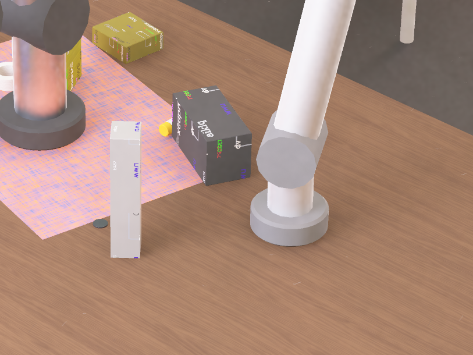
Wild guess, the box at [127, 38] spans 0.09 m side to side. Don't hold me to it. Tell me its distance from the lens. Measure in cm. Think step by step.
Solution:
Actual span ≈ 8.5 cm
Edge pixels: (101, 48), (154, 27)
Span in the image = √((154 − 101)² + (48 − 27)²) = 57 px
Focal length ≈ 2410 px
Depth = focal length × actual span ÷ span in the image = 2410 × 8.5 ÷ 57 = 359.4 cm
